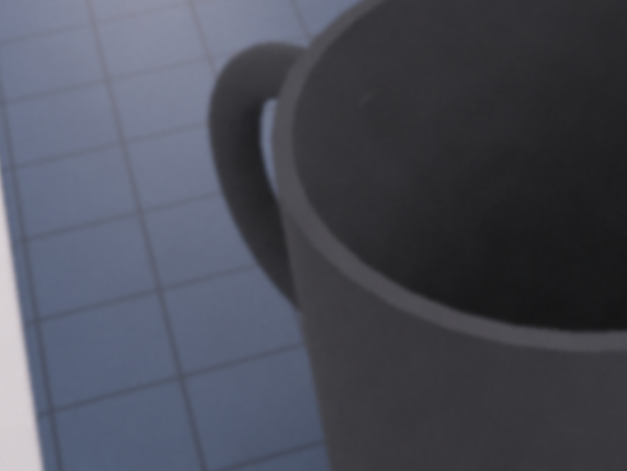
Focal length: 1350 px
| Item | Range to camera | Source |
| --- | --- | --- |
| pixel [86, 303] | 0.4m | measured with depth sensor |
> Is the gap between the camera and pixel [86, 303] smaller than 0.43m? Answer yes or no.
Yes
